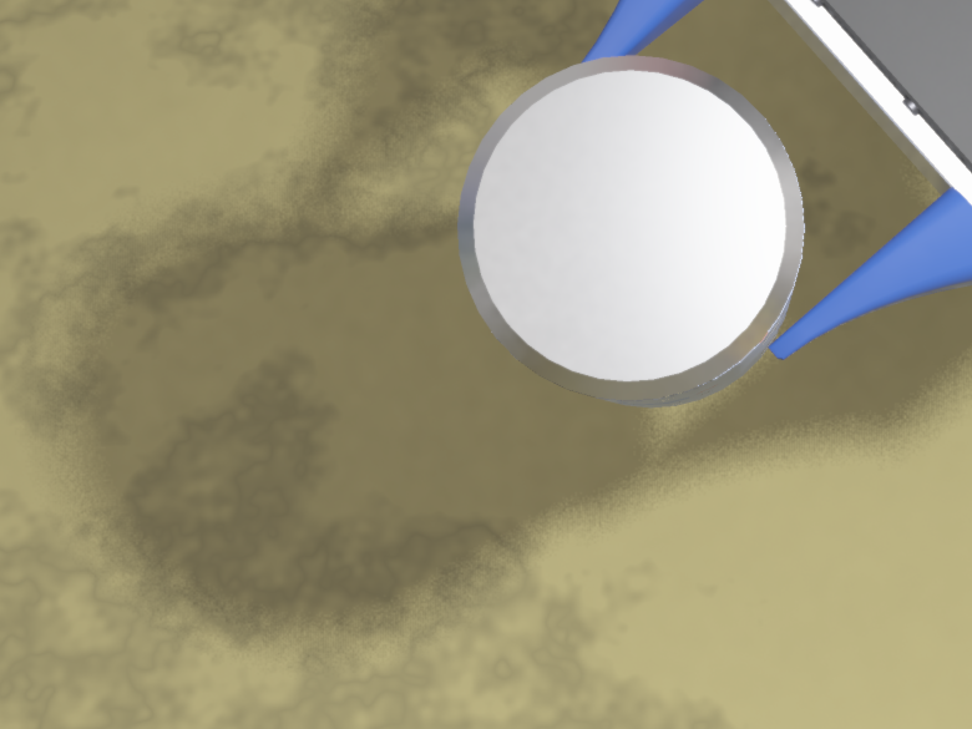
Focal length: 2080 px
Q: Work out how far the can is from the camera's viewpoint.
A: 17.2 in.
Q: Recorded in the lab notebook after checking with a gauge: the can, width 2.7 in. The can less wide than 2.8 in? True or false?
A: True.
